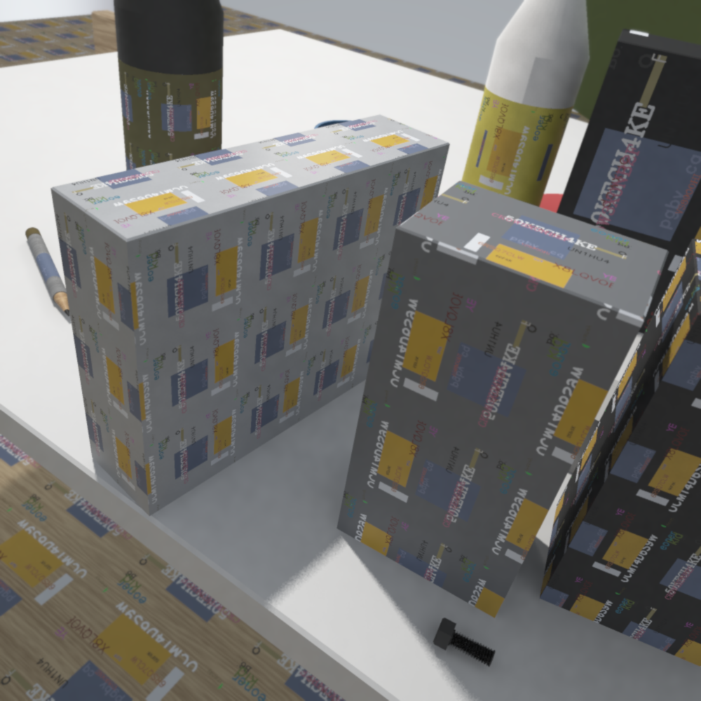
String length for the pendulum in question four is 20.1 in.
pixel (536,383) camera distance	9.4 in
